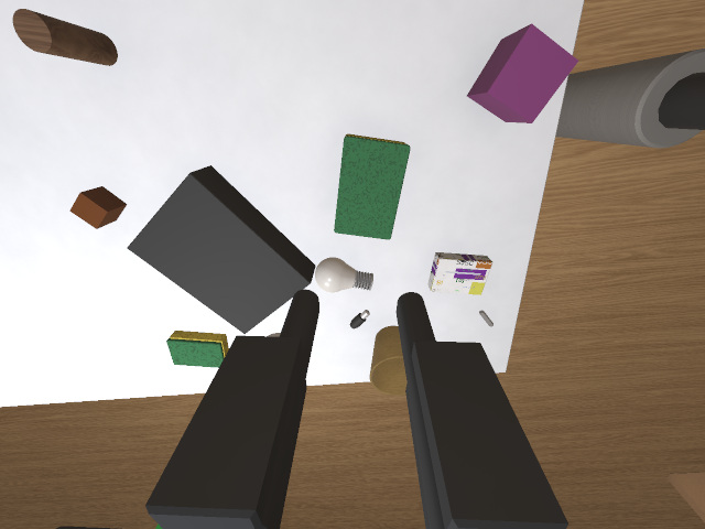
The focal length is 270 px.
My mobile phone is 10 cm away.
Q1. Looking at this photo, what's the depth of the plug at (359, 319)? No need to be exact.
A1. Around 44 cm.

